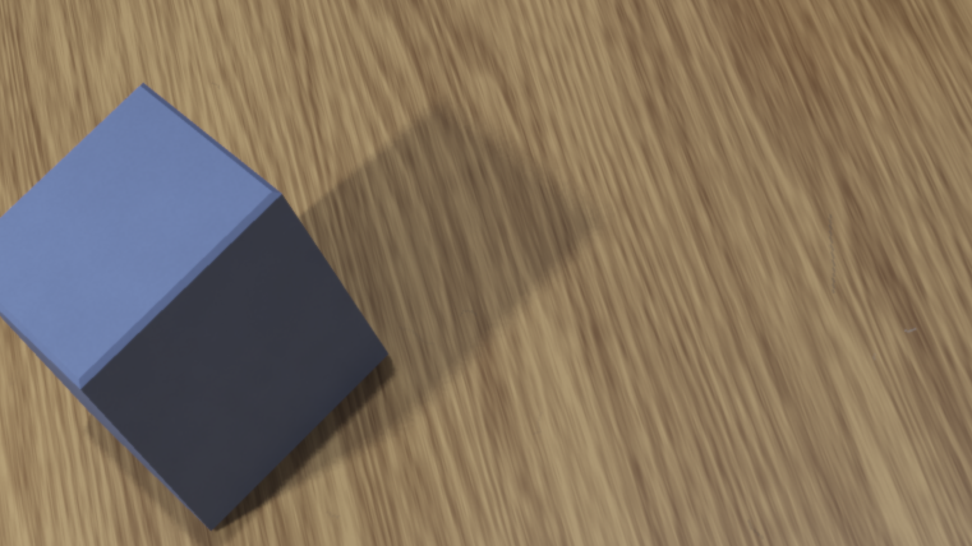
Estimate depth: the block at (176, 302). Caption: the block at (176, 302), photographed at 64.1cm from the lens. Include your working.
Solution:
Depth ≈ 64.1 cm (as stated)
So the depth is 64.1 cm.
